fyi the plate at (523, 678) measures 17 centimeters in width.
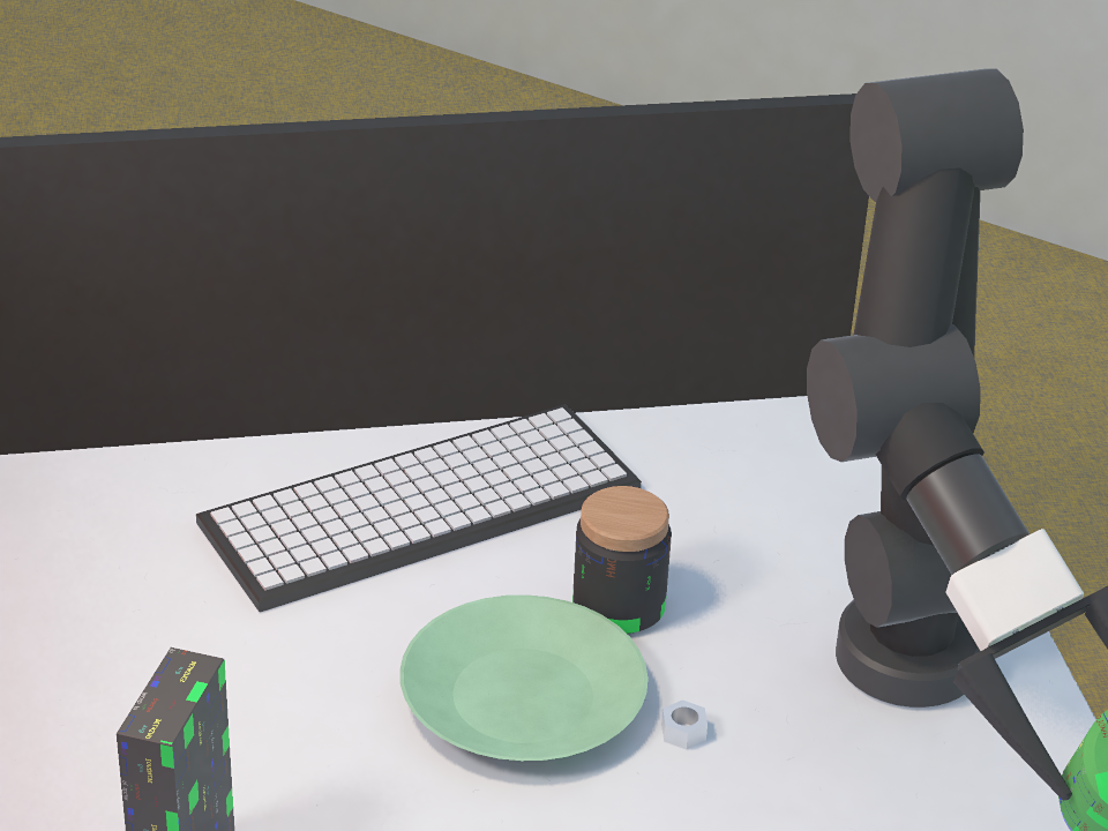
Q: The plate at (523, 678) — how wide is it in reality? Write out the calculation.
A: True size ~ 17.0 cm (as stated)
There's nothing to calculate: the width is 17.0 cm.
